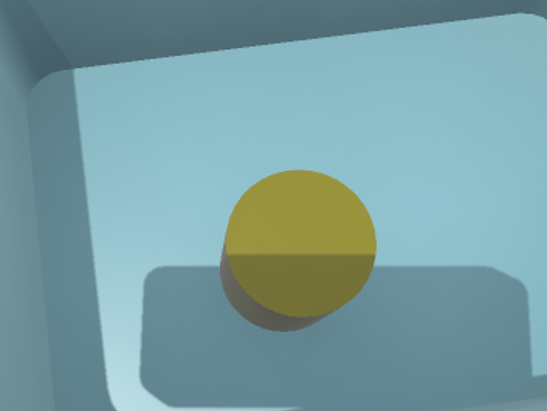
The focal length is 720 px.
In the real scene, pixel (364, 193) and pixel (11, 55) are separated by 8 cm, point to point.
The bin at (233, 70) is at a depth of 16 cm.
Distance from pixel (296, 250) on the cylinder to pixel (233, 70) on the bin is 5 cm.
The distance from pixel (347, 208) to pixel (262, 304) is 2 cm.
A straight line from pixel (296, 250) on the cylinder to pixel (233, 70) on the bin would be 5 cm long.
